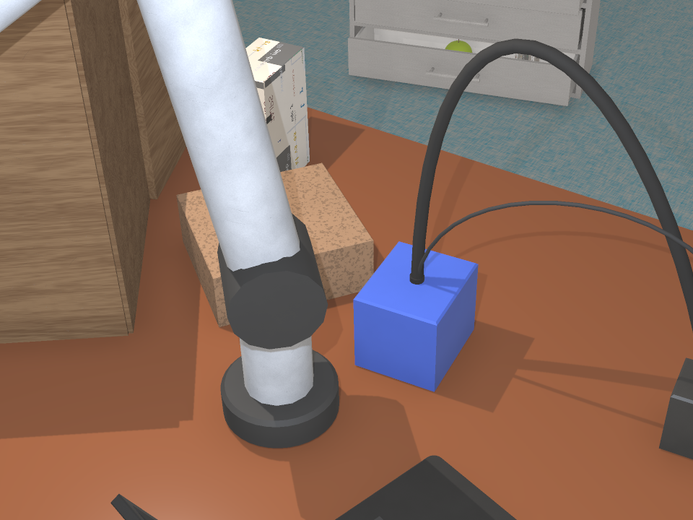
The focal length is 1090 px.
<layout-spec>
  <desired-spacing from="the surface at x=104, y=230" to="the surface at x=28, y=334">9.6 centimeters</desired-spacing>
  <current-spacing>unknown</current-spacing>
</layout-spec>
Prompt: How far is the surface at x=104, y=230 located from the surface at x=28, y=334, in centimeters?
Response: 15.7 centimeters

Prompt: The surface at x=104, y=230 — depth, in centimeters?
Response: 101.8 centimeters

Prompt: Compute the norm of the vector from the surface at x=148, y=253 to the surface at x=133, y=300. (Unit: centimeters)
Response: 10.5 centimeters

